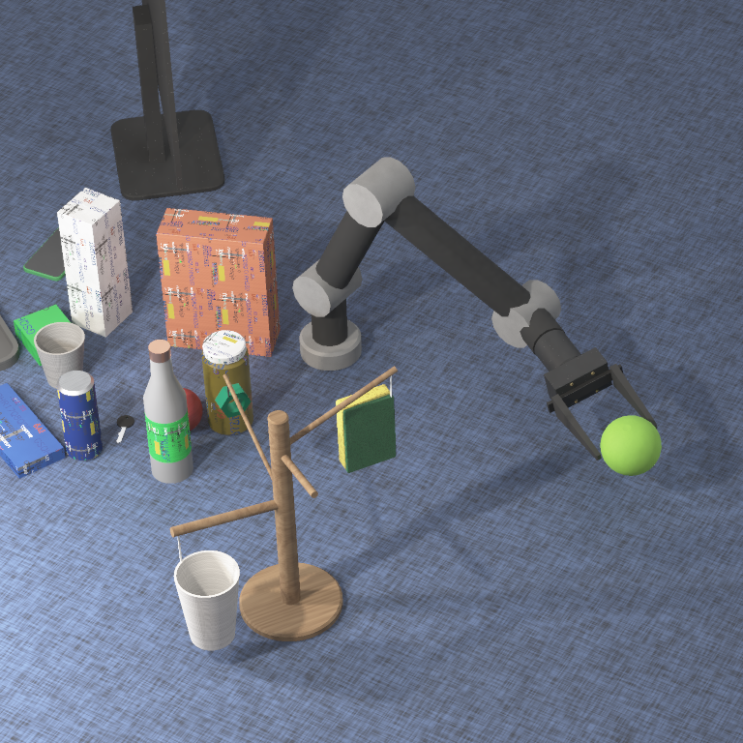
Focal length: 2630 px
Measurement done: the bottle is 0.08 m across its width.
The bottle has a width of 0.08 m.
